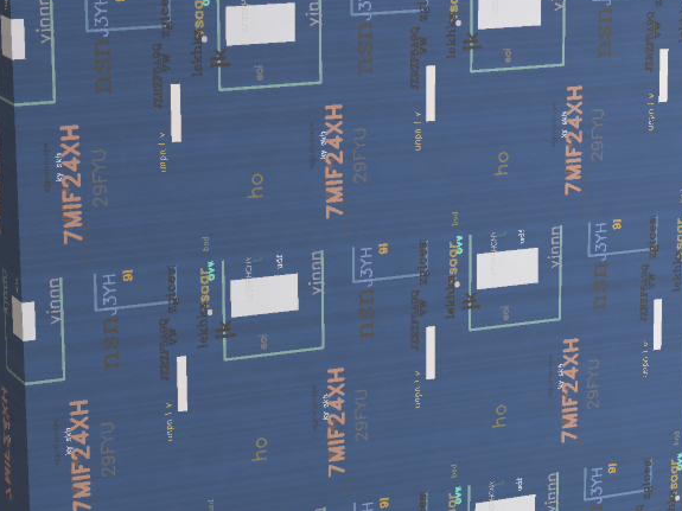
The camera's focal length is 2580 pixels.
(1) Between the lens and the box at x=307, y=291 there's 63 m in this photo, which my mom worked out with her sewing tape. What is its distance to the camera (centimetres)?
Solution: 63 m can't be right. It looks like about 63.1 centimetres.
